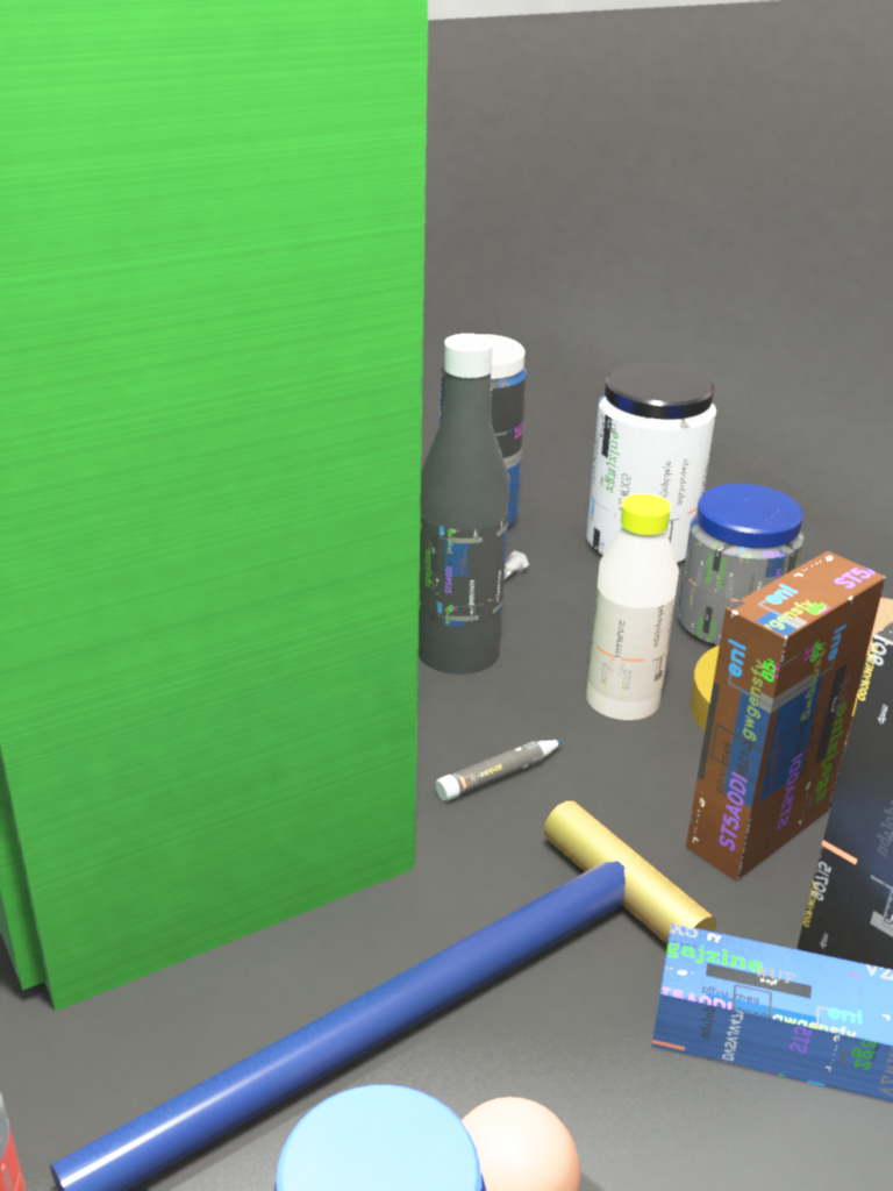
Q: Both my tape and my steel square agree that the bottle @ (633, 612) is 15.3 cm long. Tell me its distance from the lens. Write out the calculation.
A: Real span ≈ 15.3 cm (from the question)
Endpoints: (619, 718), (648, 494)
Span in pixels = sqrt((648 - 619)^2 + (718 - 494)^2) = 226 px
Focal length ≈ 1260 px
Distance = focal length * real span / span in pixels = 1260 * 15.3 / 226 = 85.3 cm
